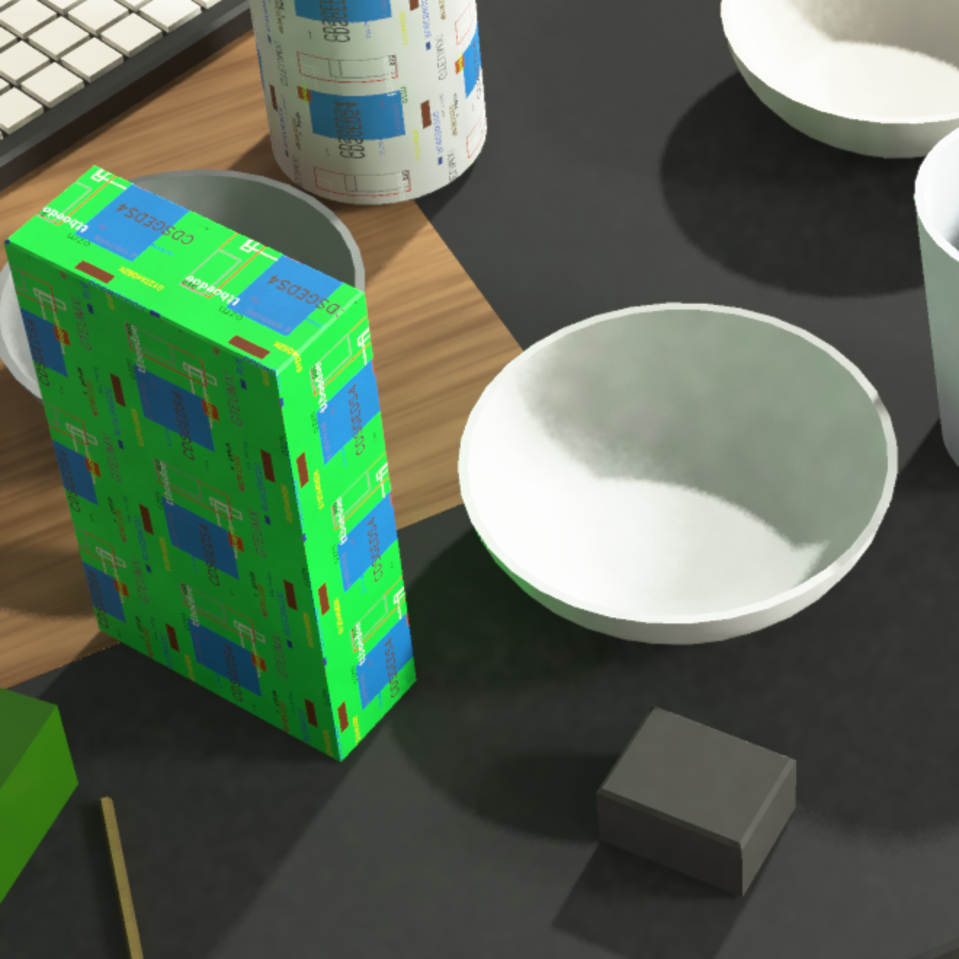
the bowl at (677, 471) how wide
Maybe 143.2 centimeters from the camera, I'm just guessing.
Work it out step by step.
Depth ≈ 95.1 cm
Edge pixels: (459, 474), (895, 474)
Span in pixels = 895 - 459 = 436 px
Focal length ≈ 3080 px
True span = depth × span in pixels / focal length = 95.1 × 436 / 3080 = 13.5 cm
